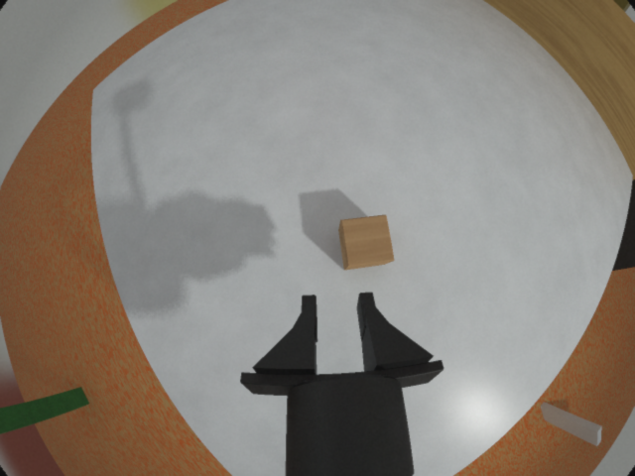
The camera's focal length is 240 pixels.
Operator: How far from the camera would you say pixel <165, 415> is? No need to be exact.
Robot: approx. 98 cm
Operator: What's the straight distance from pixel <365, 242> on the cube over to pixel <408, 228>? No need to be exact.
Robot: approx. 7 cm
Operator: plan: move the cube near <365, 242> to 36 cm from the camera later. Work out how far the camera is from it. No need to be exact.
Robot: approx. 19 cm
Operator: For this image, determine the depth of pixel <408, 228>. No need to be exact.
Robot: approx. 23 cm
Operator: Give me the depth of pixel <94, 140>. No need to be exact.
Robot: approx. 28 cm
